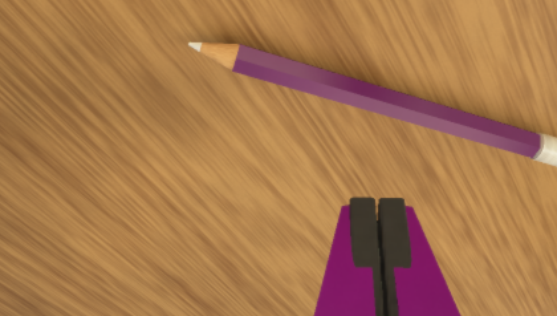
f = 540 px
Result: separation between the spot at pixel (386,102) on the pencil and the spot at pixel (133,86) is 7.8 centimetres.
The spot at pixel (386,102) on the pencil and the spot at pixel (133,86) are 7.8 centimetres apart.
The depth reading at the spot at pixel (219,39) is 15.6 centimetres.
